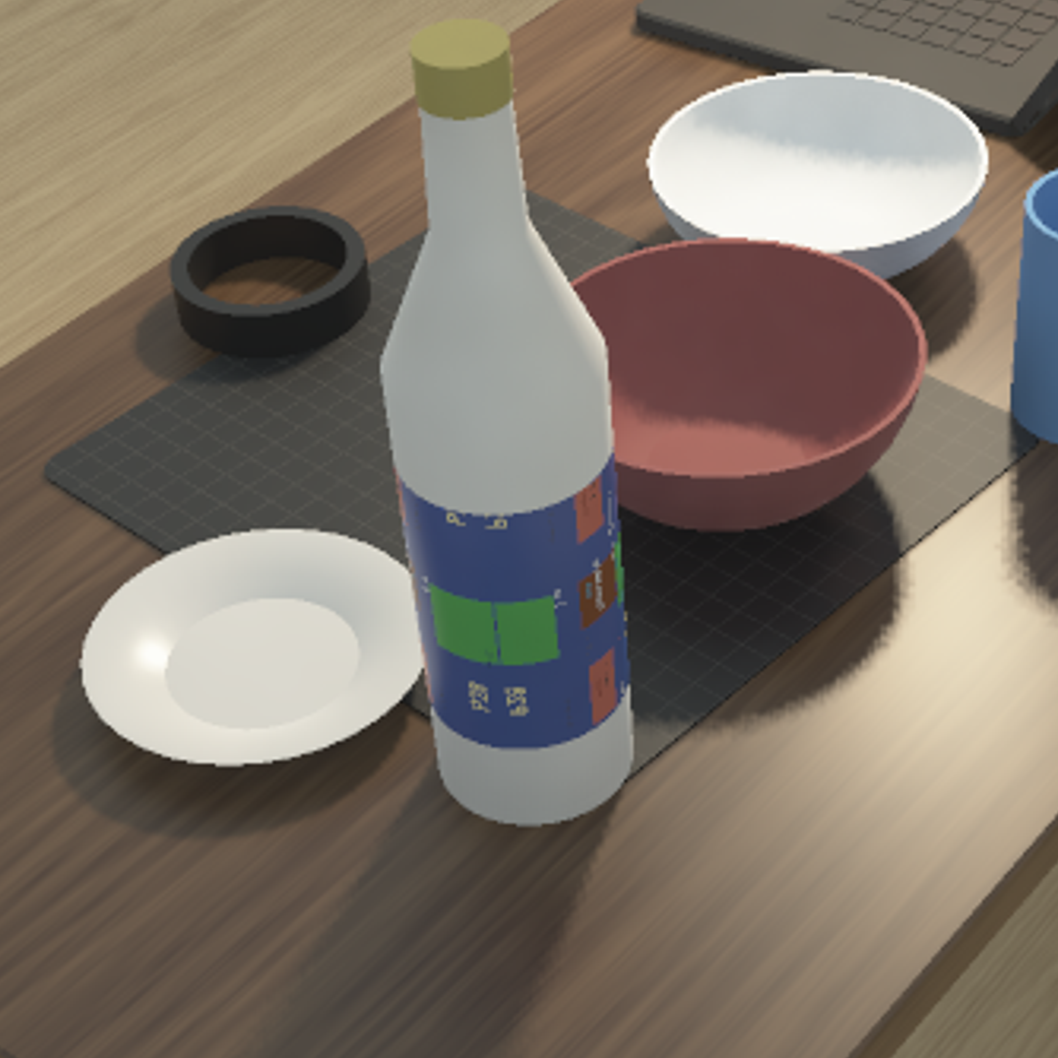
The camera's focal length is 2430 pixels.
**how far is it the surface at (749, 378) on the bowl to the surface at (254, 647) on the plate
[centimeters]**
26.2

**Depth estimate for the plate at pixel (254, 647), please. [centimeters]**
98.9

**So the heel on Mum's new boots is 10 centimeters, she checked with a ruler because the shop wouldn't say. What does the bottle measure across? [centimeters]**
7.3

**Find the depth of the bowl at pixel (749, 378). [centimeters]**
109.2

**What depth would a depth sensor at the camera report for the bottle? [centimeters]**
79.8

